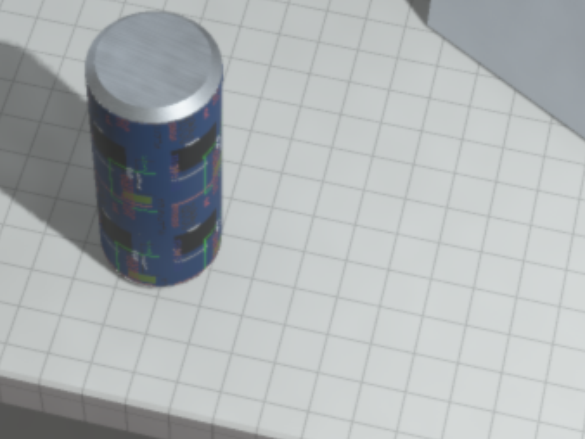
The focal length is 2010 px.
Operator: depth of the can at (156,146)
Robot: 770 millimeters.
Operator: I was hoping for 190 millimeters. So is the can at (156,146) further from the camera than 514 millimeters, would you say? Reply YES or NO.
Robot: YES.
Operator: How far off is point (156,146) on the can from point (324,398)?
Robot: 142 millimeters.
